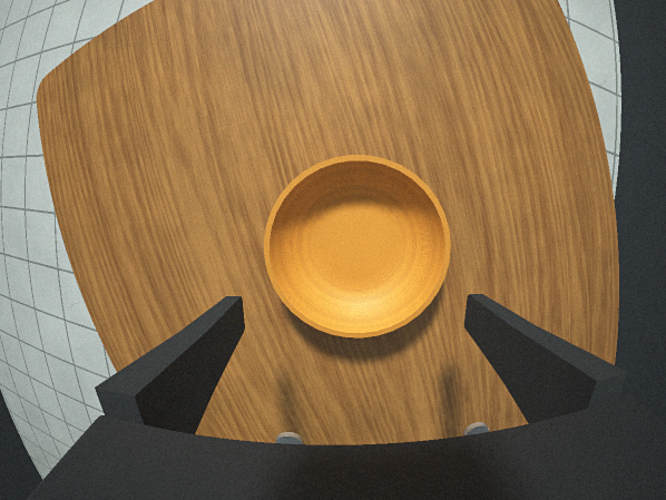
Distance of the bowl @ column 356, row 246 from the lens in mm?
192 millimetres
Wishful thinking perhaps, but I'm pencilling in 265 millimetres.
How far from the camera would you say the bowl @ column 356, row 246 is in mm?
192 millimetres
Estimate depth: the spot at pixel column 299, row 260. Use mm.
191 millimetres
